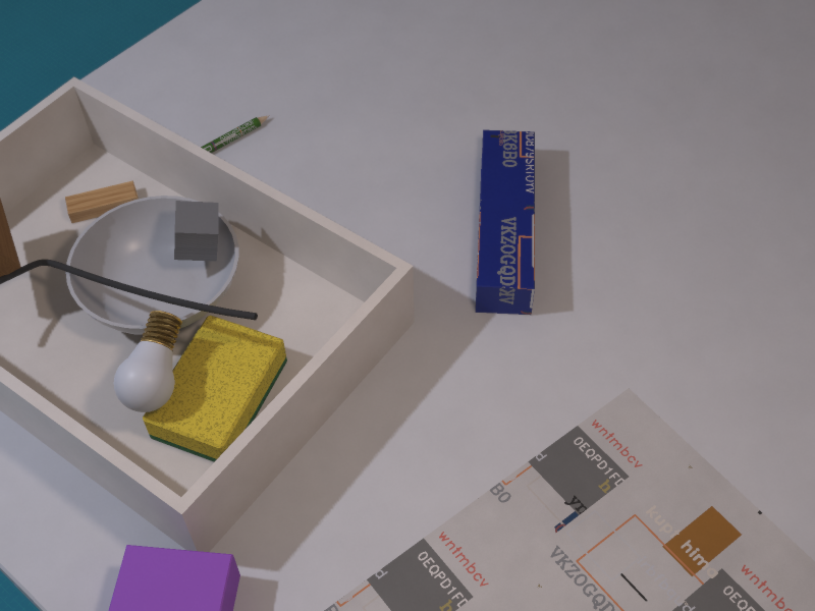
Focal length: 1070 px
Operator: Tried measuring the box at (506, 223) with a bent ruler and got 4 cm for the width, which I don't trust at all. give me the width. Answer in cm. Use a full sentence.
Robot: The width across the box at (506, 223) works out to 4.6 cm.
